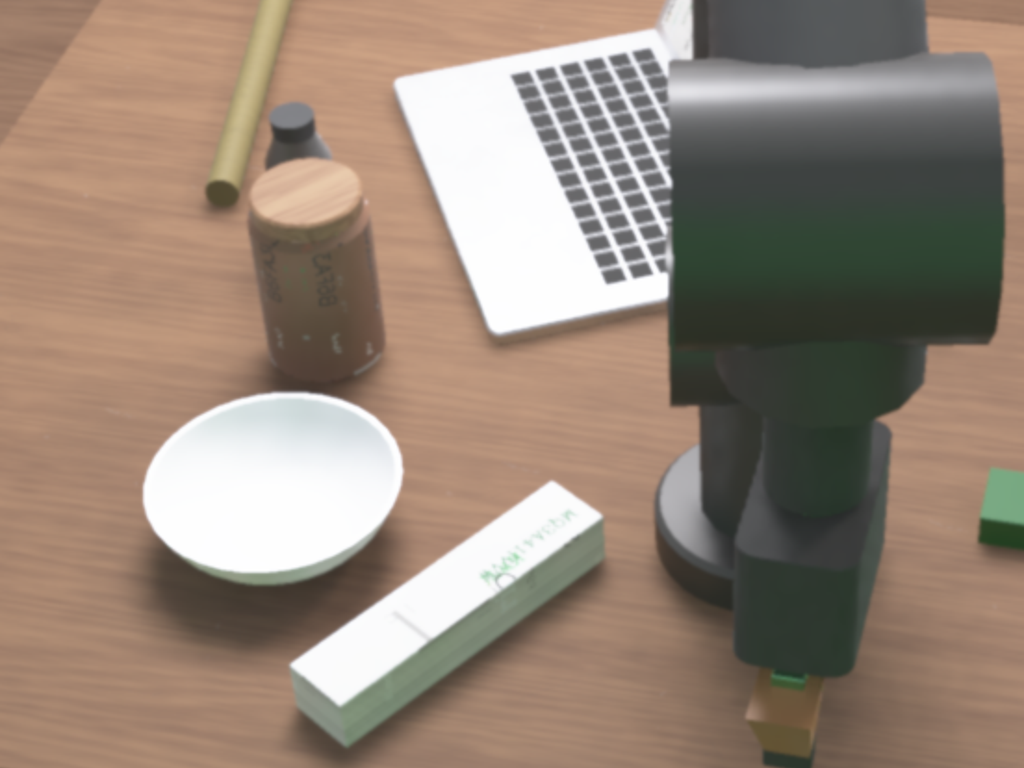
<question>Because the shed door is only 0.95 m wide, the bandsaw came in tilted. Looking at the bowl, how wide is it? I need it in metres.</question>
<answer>0.15 m</answer>
